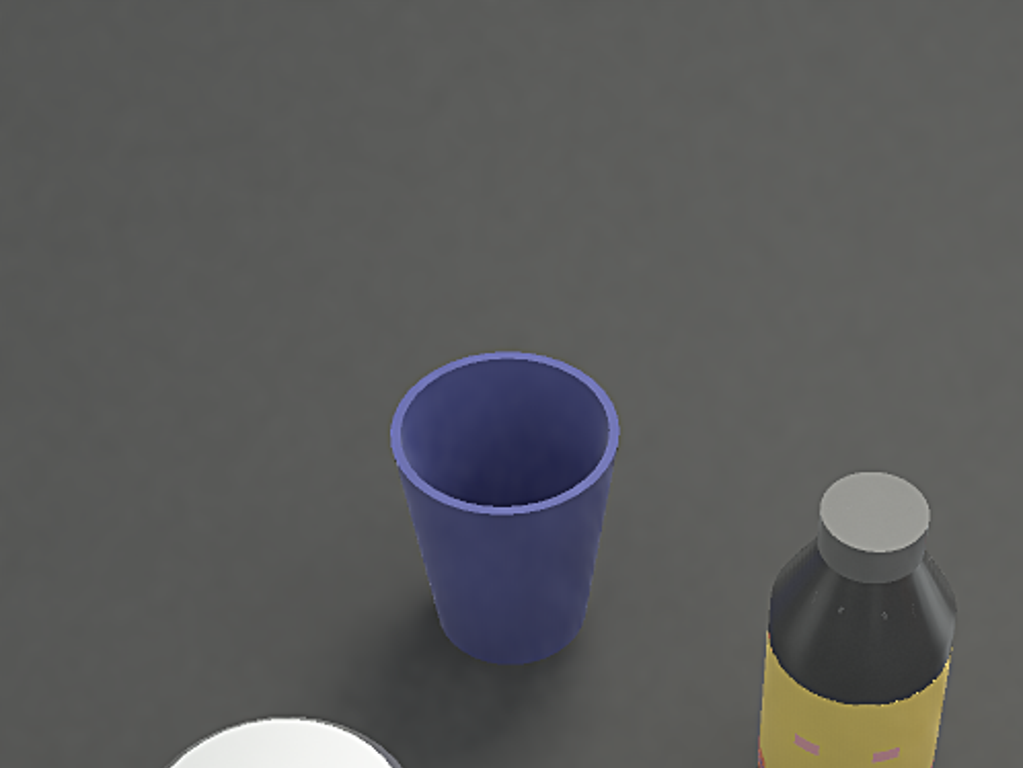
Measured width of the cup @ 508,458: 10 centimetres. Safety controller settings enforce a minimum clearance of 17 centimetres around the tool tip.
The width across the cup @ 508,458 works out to 10 centimetres.
